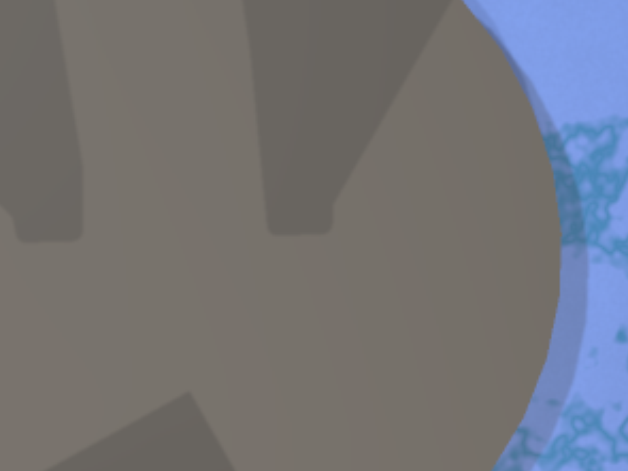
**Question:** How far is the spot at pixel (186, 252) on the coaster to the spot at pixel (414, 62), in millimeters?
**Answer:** That's roughly 39 mm.

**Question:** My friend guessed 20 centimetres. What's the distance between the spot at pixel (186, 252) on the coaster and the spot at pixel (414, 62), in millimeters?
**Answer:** I get 39 mm.

